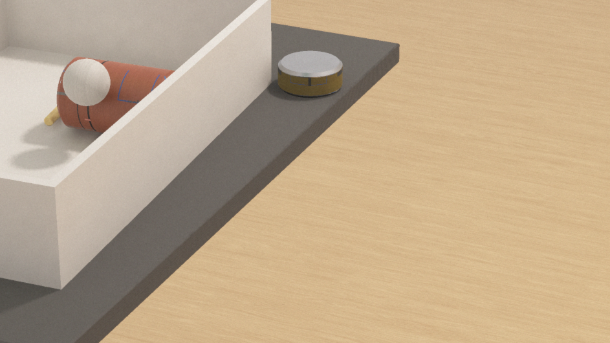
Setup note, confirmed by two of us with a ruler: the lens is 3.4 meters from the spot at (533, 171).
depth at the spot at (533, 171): 3.4 meters
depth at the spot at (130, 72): 1.8 meters
